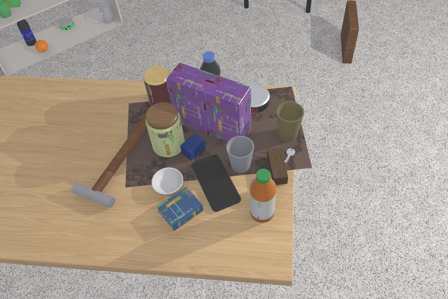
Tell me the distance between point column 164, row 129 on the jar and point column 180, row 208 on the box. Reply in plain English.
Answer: Straight-line distance, point column 164, row 129 on the jar to point column 180, row 208 on the box: 0.195 m.
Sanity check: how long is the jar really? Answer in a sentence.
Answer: The overall length of the jar works out to 0.144 m.
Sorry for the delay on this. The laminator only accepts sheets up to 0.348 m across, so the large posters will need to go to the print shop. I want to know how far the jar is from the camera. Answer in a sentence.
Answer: The camera sees the jar at a depth of 1.133 m.
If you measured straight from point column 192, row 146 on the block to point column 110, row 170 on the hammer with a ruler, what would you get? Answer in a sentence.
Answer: A straight line from point column 192, row 146 on the block to point column 110, row 170 on the hammer would be 0.216 m long.
